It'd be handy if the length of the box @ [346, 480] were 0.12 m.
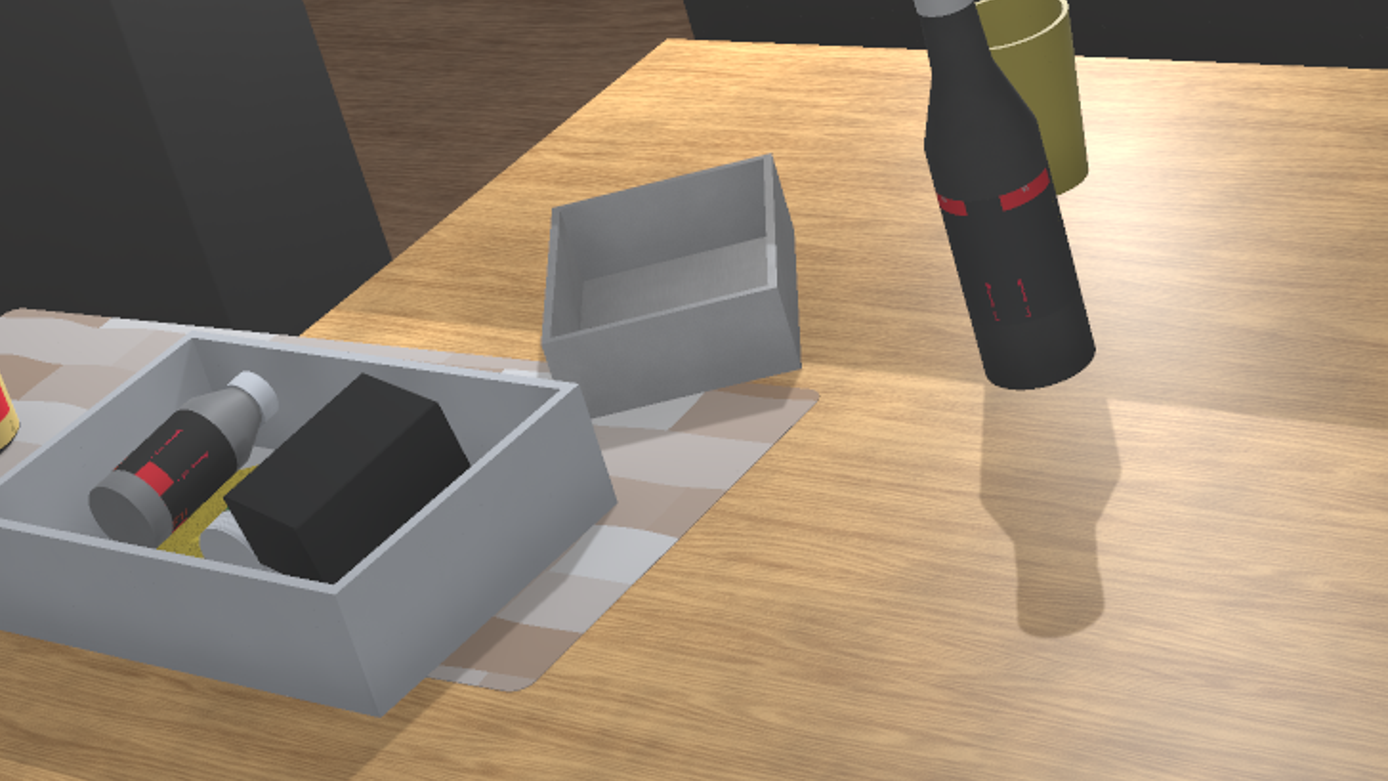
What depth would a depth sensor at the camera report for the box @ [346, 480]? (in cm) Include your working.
Real size: about 12.3 cm
Edge pixels: (258, 556), (435, 403)
Apparent size = sqrt((435 - 258)^2 + (556 - 403)^2) = 234 px
Focal length: about 3710 px
Depth = focal length * real size / apparent size = 3710 * 12.3 / 234 = 195.0 cm
